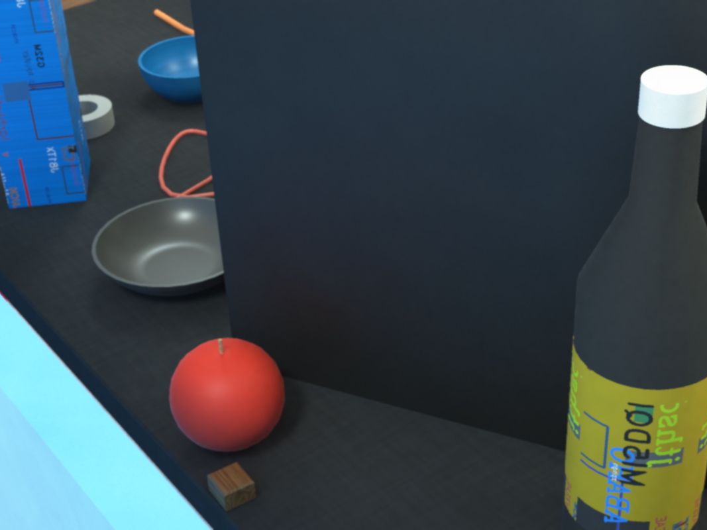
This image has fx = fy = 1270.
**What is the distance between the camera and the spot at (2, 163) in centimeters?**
108.1 cm

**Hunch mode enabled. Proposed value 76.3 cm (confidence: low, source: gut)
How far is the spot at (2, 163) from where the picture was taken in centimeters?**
108.1 cm

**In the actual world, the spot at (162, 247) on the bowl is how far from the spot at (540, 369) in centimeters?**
37.3 cm

